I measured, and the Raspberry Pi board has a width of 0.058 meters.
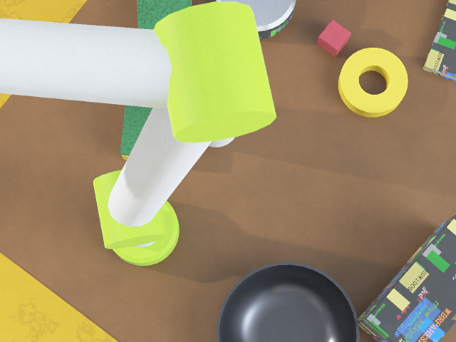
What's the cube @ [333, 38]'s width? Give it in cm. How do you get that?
Distance ~ 103.7 cm
Endpoints: (324, 30), (344, 45)
Apparent size = sqrt((344 - 324)**2 + (45 - 30)**2) = 25 px
Focal length ~ 1000 px
Real size = distance * apparent size / focal length = 103.7 * 25 / 1000 = 2.6 cm
